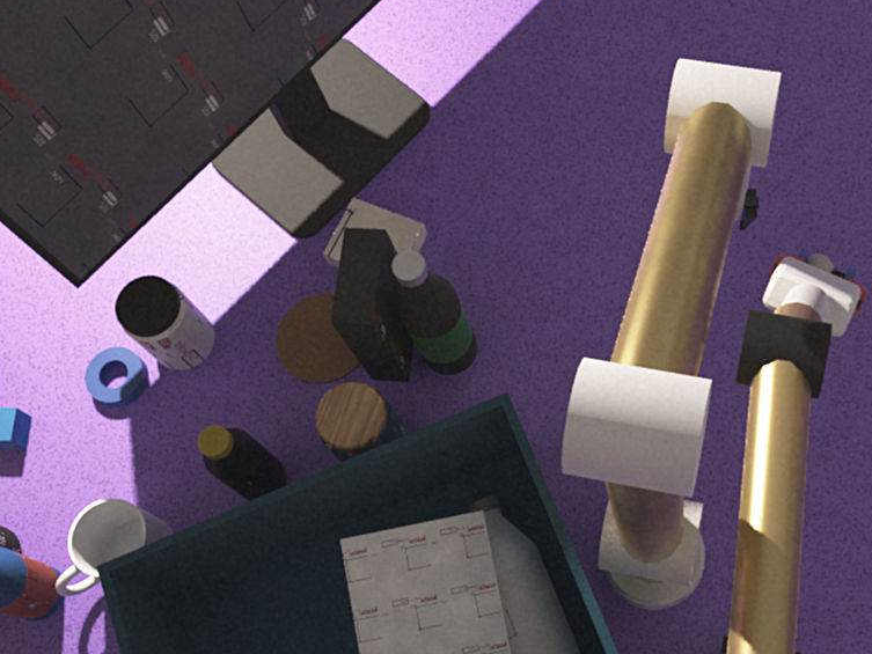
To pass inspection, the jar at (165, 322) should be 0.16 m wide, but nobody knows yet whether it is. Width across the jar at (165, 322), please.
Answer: 0.07 m
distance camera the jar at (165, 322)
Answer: 1.31 m
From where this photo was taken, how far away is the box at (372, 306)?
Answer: 1.23 m
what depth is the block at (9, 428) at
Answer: 1.37 m
